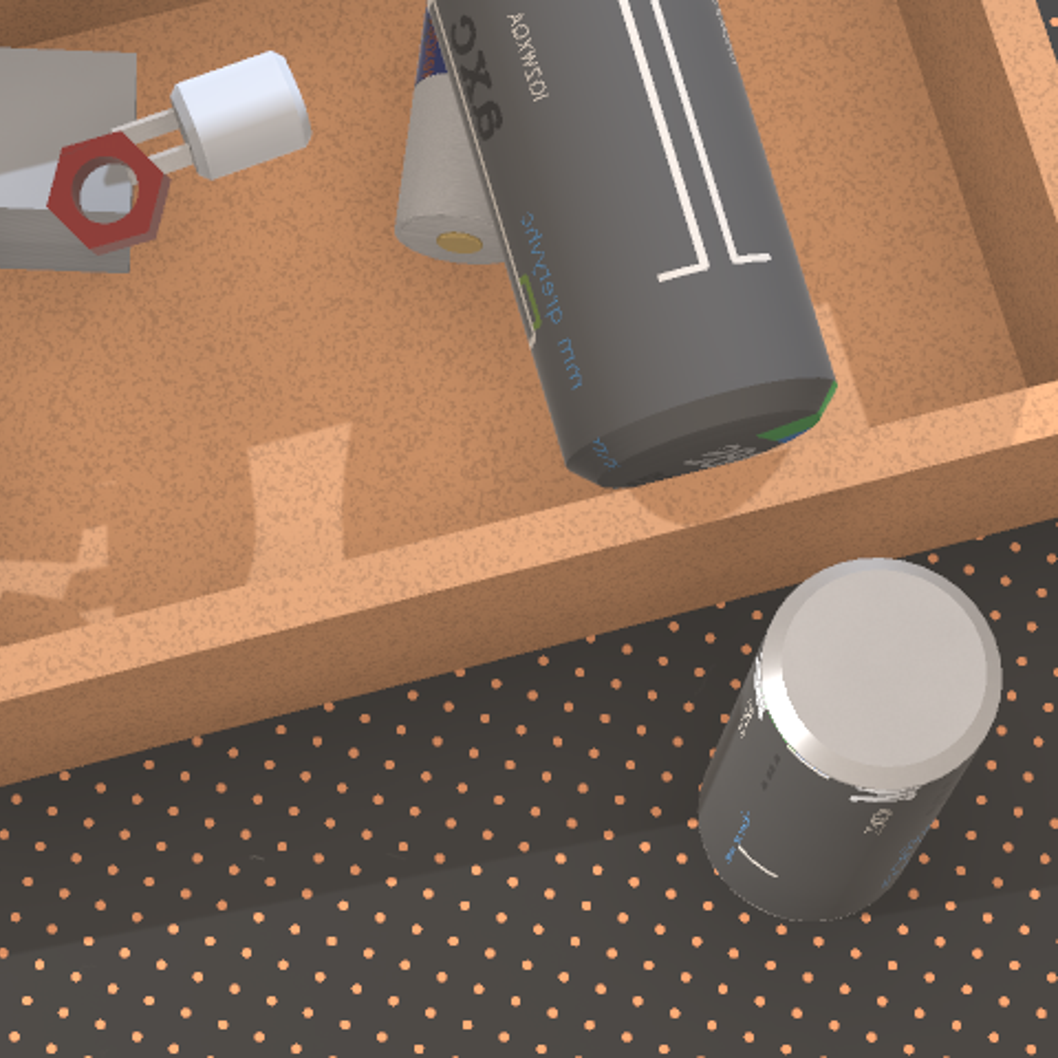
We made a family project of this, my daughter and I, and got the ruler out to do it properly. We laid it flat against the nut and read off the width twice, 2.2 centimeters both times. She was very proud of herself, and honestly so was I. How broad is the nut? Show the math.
Actual span ≈ 2.2 cm, as given
No estimate is needed, so the answer is 2.2 cm.
